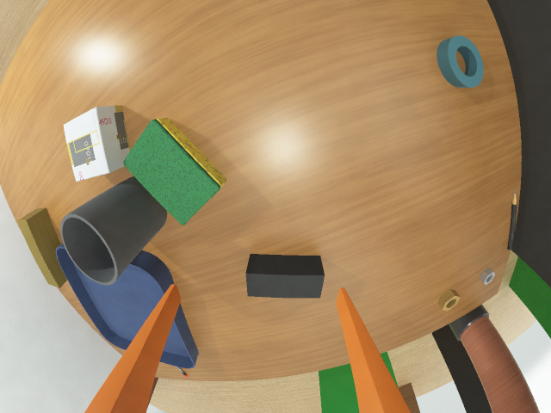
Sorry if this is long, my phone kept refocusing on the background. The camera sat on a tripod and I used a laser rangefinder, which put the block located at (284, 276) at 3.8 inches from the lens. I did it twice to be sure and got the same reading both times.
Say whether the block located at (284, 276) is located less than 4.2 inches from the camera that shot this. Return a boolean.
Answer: true
